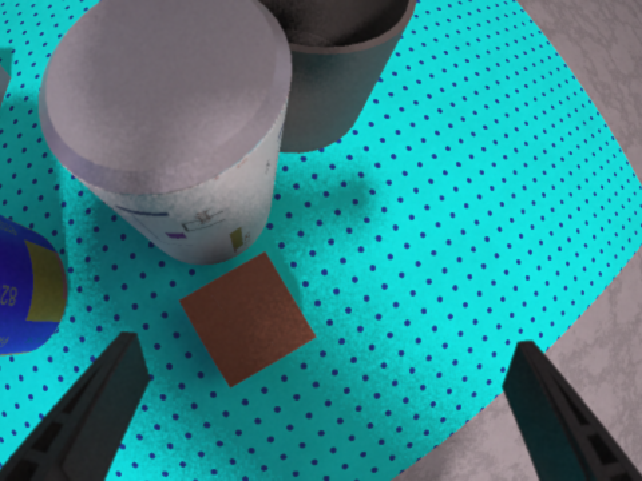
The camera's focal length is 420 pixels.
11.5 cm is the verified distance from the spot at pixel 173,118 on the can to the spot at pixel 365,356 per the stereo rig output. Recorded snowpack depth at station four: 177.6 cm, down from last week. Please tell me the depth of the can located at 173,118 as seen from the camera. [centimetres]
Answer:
6.3 cm.
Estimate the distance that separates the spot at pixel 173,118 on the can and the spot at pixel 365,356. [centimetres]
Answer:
It comes to 11.5 cm.
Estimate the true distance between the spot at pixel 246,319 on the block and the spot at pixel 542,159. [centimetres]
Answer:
Straight line: 15.7 cm.
